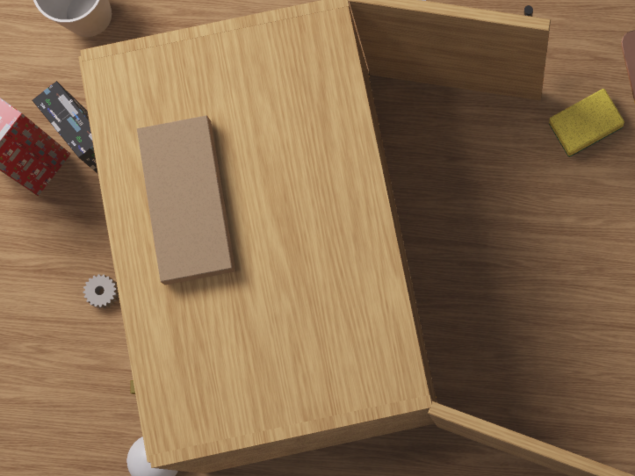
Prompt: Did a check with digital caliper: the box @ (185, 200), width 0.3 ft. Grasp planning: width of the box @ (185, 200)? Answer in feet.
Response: The stated value is 0.3 ft.

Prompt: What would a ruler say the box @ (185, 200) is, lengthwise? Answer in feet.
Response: 0.7 ft.

